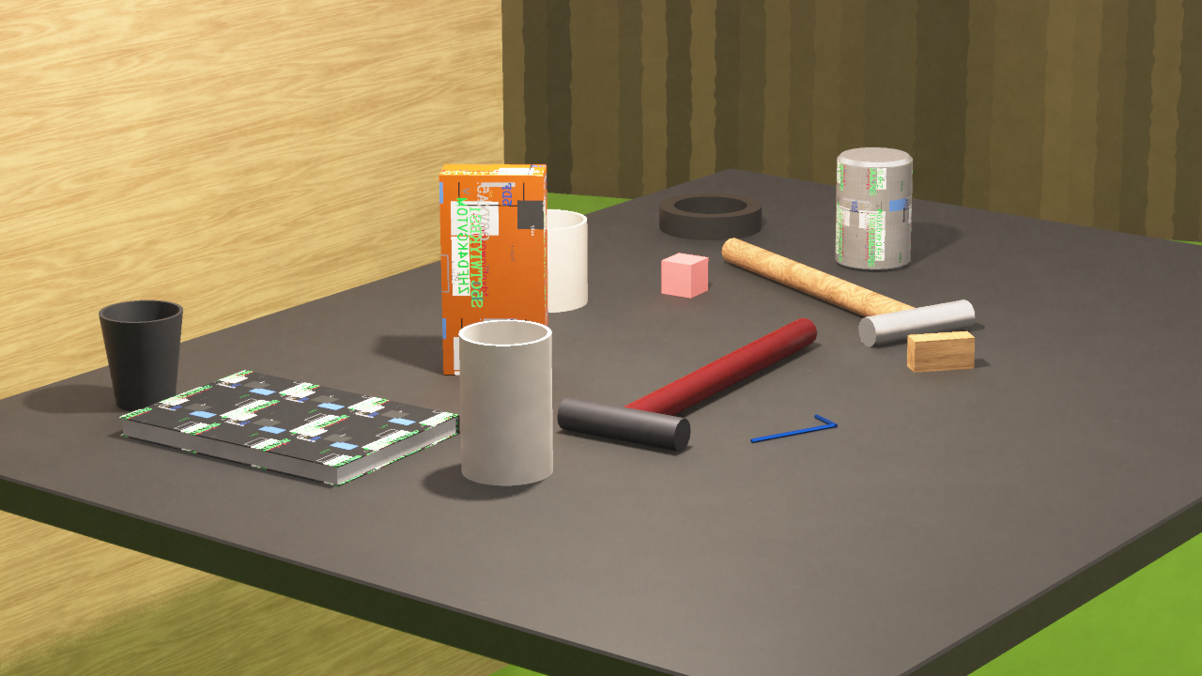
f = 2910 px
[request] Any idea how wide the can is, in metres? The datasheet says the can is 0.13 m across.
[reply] 0.13 m wide.
